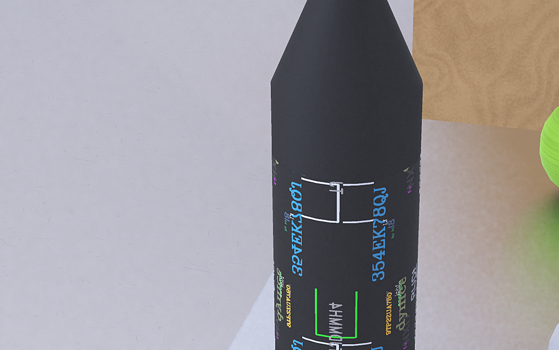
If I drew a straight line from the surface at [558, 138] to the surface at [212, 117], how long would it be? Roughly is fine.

Roughly 227 centimetres

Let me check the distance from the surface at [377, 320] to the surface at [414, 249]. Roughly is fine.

Roughly 4 centimetres

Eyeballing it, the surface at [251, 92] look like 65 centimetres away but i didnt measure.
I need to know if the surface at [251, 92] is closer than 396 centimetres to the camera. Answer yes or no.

Yes

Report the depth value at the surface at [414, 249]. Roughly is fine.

Roughly 76 centimetres

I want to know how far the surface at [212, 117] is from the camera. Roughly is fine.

Roughly 324 centimetres

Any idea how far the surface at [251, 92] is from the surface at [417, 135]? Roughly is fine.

Roughly 265 centimetres

